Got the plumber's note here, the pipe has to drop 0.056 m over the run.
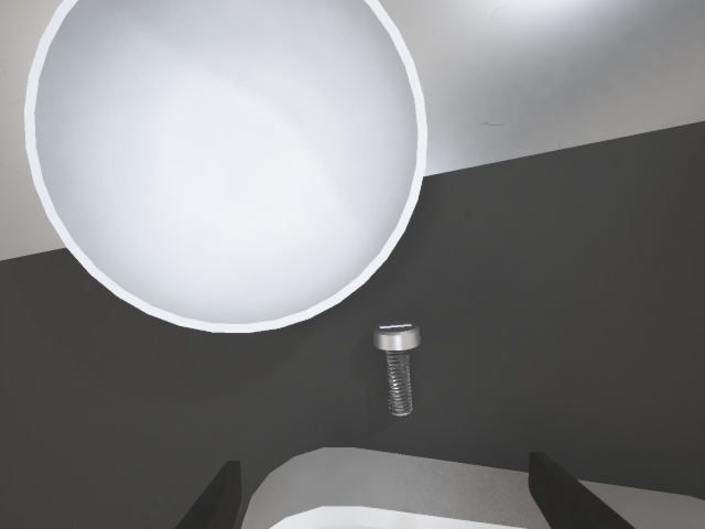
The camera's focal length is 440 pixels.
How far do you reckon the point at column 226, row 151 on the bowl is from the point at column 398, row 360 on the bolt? about 0.107 m
